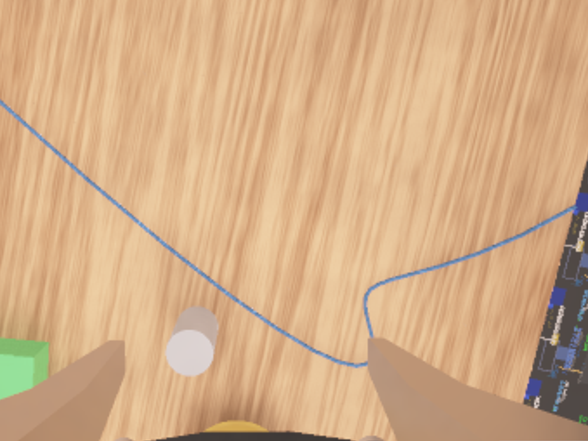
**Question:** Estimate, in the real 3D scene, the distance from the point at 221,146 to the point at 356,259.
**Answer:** approx. 15 centimeters

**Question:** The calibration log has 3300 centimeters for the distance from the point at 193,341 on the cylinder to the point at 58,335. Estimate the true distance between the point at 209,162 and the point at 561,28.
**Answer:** approx. 30.8 centimeters

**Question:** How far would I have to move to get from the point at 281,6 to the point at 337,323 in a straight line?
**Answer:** approx. 27.3 centimeters

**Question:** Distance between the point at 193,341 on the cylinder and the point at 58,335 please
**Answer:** Roughly 13.9 centimeters. The 3300 centimeters figure must have the wrong number or unit.

